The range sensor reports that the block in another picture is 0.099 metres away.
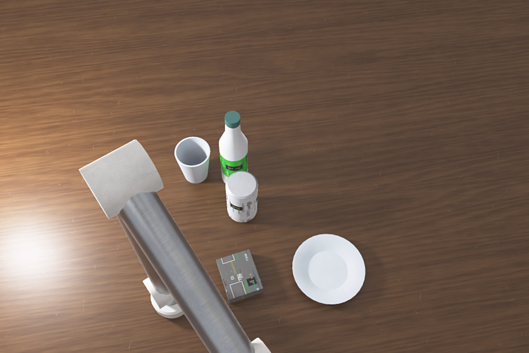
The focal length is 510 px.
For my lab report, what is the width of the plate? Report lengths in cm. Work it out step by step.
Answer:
Distance from the camera ≈ 106.1 cm
Endpoints: (292, 269), (364, 269)
Span in pixels = 364 - 292 = 72 px
Real span = distance from the camera · span in pixels / focal length = 106.1 · 72 / 510 = 15.0 cm
